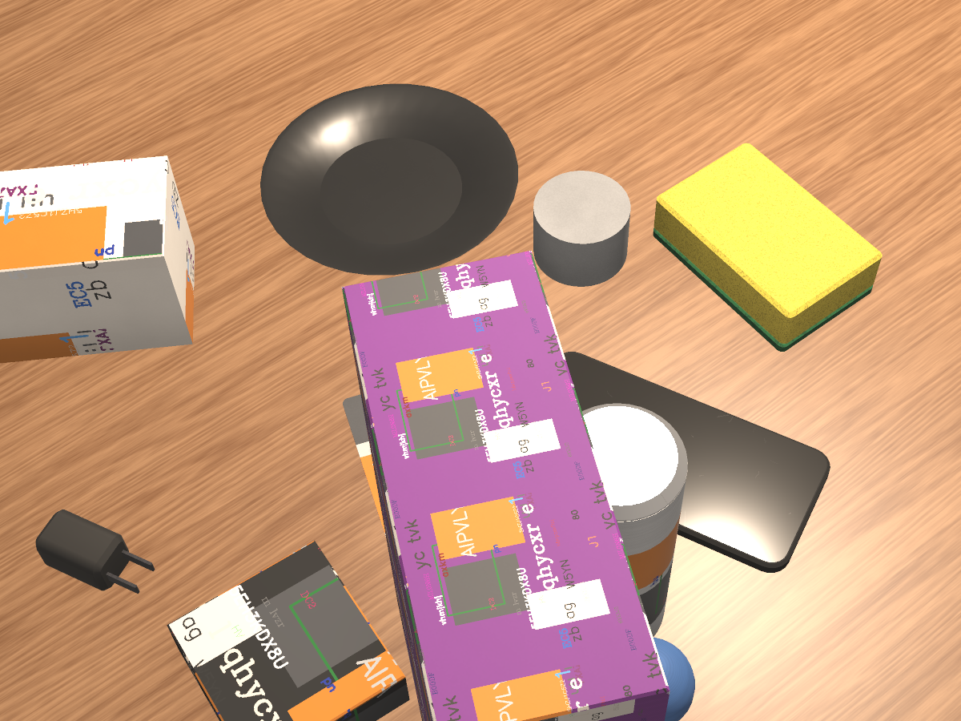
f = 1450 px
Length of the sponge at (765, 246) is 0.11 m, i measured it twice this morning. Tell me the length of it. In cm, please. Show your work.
True size = 11.0 cm (your figure)
Answer: 11.0 cm
